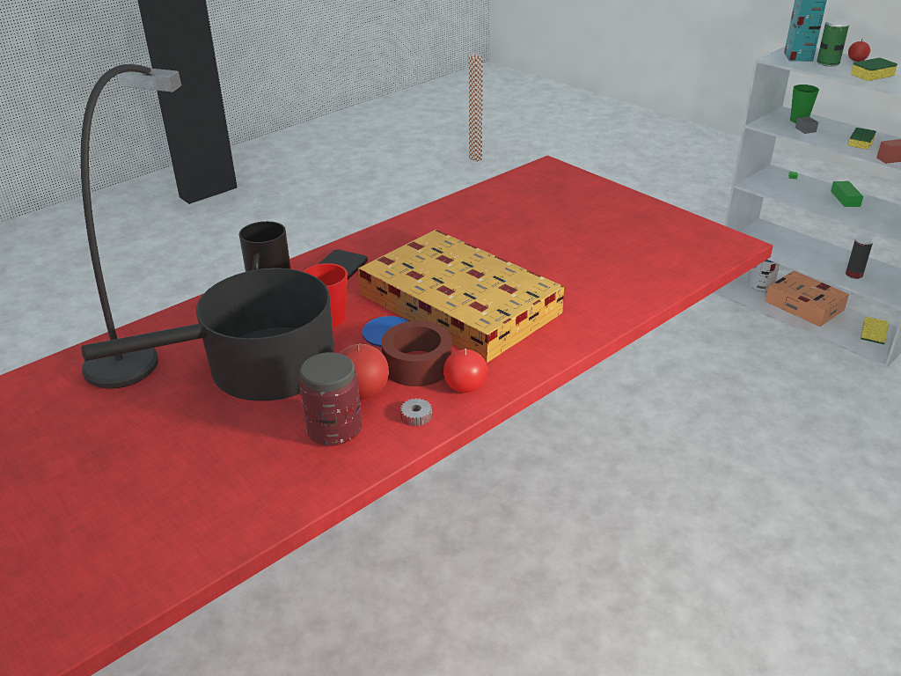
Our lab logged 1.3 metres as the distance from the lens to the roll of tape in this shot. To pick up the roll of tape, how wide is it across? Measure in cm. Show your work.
Distance from the camera = 130.0 cm (from the question)
Endpoints: (382, 353), (451, 353)
Apparent span = 451 − 382 = 69 px
Focal length ≈ 870 px
Actual span = distance from the camera × apparent span / focal length = 130.0 × 69 / 870 = 10.3 cm
